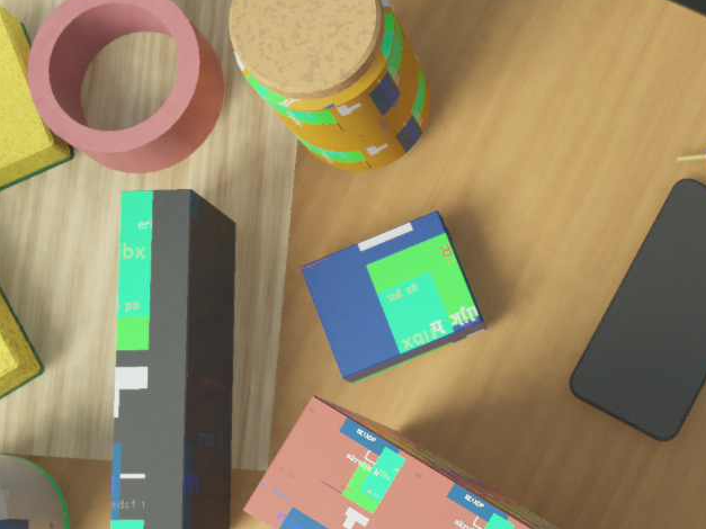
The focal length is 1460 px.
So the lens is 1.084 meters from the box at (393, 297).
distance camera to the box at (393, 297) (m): 1.084
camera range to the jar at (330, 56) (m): 0.947
